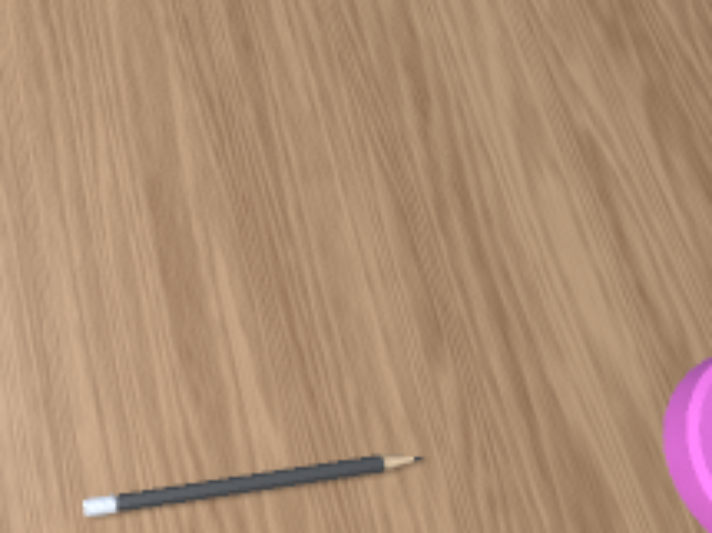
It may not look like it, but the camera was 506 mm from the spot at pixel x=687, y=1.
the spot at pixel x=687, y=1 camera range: 506 mm
